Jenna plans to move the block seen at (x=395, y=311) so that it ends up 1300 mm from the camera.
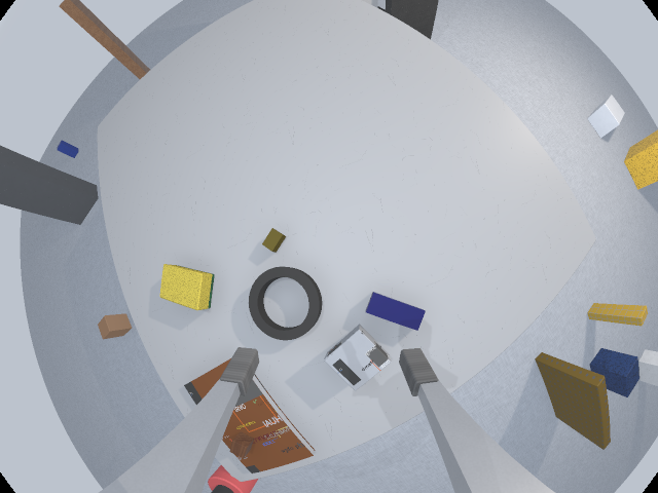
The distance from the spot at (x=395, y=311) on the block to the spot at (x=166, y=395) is 1653 mm.
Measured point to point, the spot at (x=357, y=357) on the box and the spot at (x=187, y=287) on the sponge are 276 mm apart.
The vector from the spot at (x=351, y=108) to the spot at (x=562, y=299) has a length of 1466 mm.
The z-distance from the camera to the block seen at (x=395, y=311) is 316 mm.
